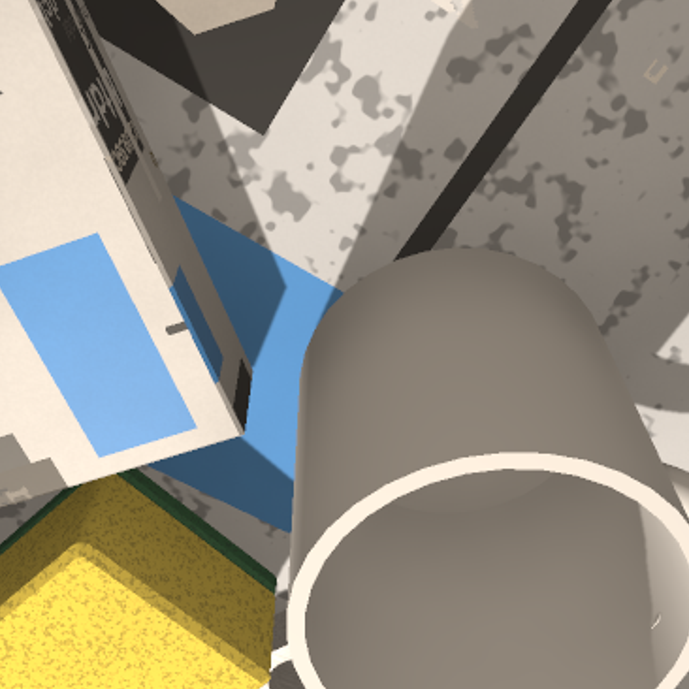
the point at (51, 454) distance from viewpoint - 20.9 cm
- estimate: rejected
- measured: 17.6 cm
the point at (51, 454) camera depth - 17.6 cm
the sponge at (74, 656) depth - 18.9 cm
